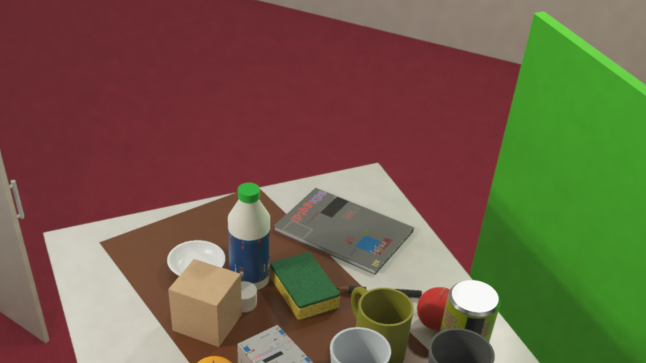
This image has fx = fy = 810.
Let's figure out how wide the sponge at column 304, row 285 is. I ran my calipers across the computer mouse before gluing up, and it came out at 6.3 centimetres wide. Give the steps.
Distance ≈ 118.6 cm
Opposite edges: (284, 298), (324, 272)
Size in the image = √((324 - 284)² + (298 - 272)²) = 48 px
Actual size = distance × size in the image / focal length = 118.6 × 48 / 810 = 7.0 cm
